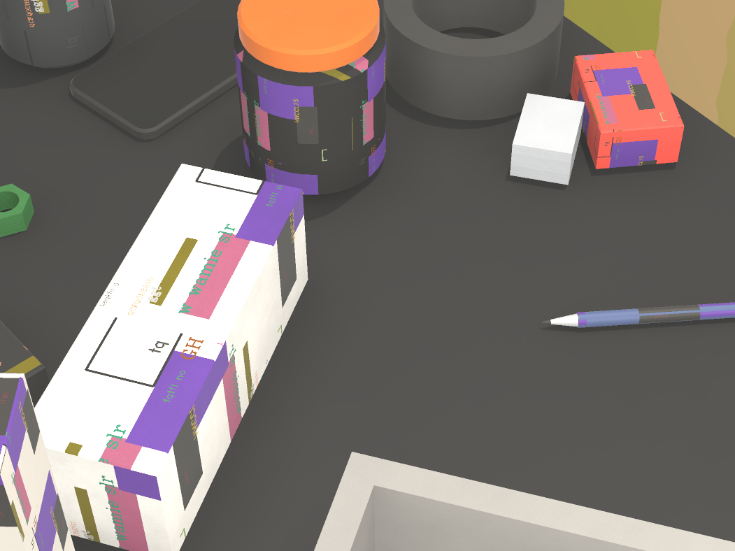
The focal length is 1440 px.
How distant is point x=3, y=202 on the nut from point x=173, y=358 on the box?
Approximately 21.5 cm.
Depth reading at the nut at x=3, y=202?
Approximately 81.6 cm.
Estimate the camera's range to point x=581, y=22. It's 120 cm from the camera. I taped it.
120 cm.
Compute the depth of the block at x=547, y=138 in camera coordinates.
Approximately 78 cm.
